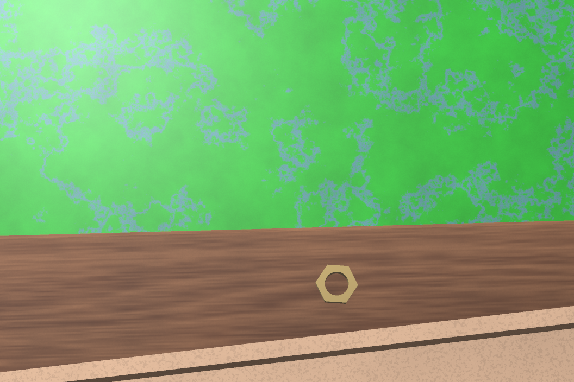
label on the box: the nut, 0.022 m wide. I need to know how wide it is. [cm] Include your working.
Real size ≈ 2.2 cm (from the question)
So the width is 2.2 cm.
